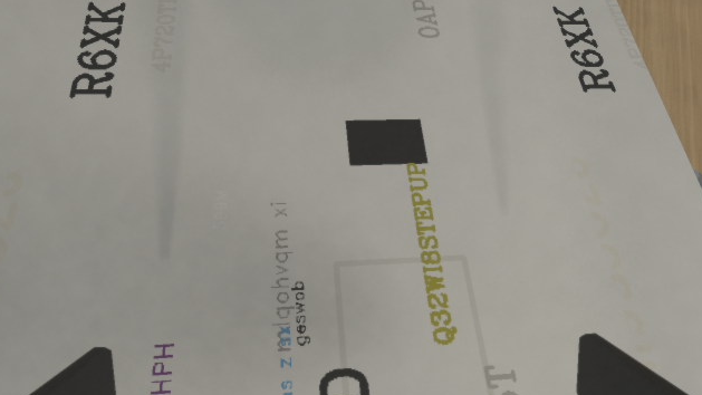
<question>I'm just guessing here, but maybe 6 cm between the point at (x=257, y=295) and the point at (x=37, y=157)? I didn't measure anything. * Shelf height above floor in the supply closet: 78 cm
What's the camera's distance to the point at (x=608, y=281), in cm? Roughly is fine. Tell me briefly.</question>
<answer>The camera sees the point at (x=608, y=281) at a depth of 14 cm.</answer>
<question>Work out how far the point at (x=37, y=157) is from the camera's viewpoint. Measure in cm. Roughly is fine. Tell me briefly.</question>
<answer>The range from the camera to the point at (x=37, y=157) is 14 cm.</answer>
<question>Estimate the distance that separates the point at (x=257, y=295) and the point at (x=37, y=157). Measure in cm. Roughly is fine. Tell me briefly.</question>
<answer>A string stretched from the point at (x=257, y=295) to the point at (x=37, y=157) would measure 7 cm.</answer>
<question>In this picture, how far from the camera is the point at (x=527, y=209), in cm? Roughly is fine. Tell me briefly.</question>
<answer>The point at (x=527, y=209) is at a depth of 15 cm.</answer>
